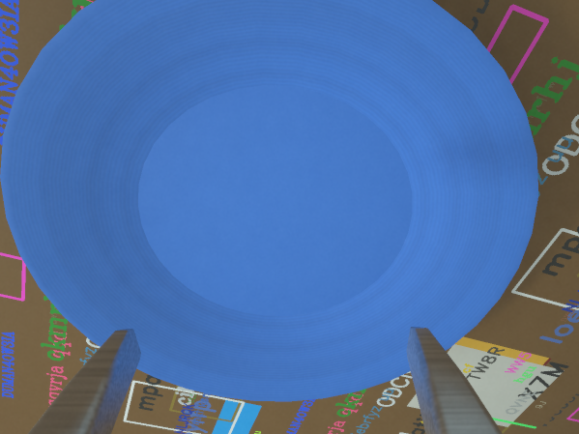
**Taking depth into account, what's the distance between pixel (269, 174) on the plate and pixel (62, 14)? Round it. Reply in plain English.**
Around 4 inches.

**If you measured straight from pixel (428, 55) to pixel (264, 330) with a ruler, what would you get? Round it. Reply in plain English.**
They're about 6 inches apart.

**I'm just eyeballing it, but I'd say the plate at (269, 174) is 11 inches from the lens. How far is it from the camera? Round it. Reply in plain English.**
Its depth is about 8 inches.

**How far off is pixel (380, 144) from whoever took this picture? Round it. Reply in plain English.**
It's roughly 7 inches from the lens.

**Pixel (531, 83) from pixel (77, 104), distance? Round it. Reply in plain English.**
7 inches

